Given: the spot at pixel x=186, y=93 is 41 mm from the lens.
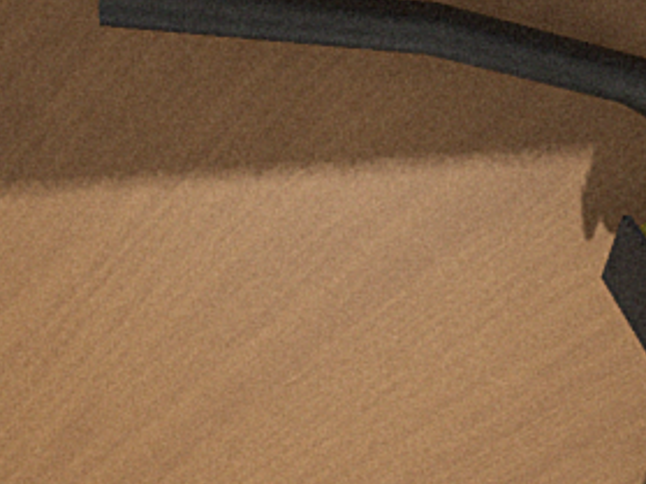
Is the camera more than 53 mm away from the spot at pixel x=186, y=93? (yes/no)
No.
